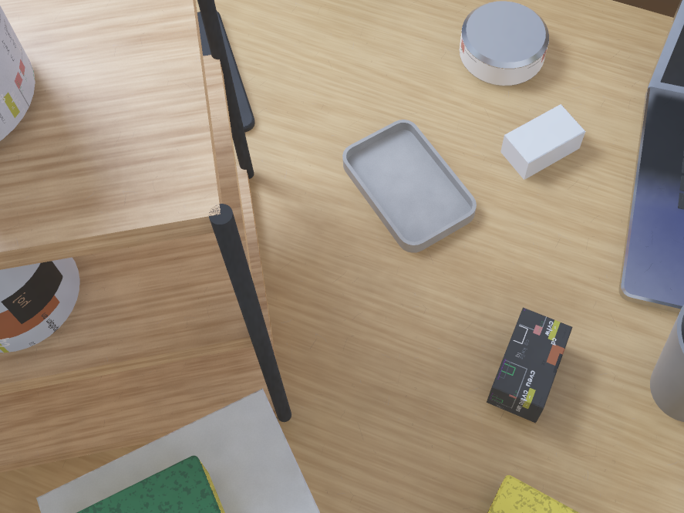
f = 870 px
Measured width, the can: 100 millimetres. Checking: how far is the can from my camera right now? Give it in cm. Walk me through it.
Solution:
Physical size = 10.0 cm (given)
Endpoints: (460, 38), (547, 48)
Apparent size = sqrt((547 - 460)**2 + (48 - 38)**2) = 88 px
Distance = focal length * physical size / apparent size = 870 * 10.0 / 88 = 98.9 cm
